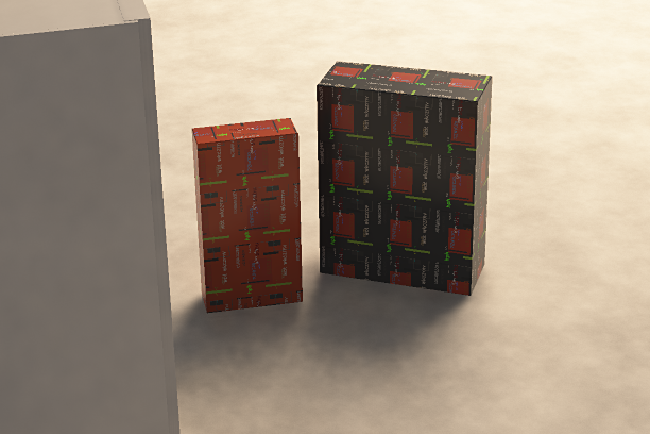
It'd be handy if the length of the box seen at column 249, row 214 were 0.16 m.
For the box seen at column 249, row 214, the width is 0.1 m.
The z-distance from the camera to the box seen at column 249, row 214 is 1.38 m.
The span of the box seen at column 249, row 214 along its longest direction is 0.19 m.
